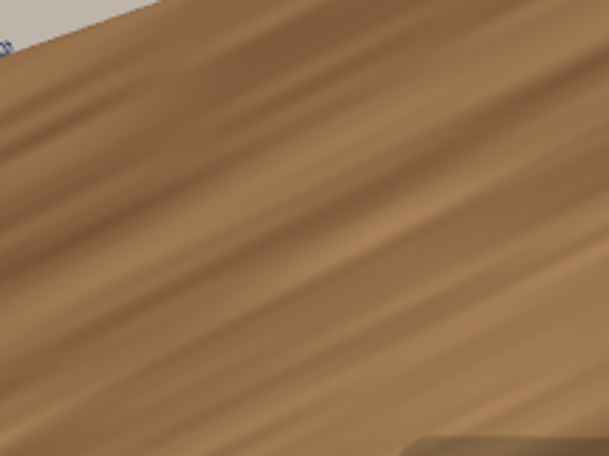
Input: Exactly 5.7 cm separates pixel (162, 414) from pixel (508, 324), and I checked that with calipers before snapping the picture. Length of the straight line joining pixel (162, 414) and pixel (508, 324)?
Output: 5.7 cm
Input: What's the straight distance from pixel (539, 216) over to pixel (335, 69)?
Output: 4 cm
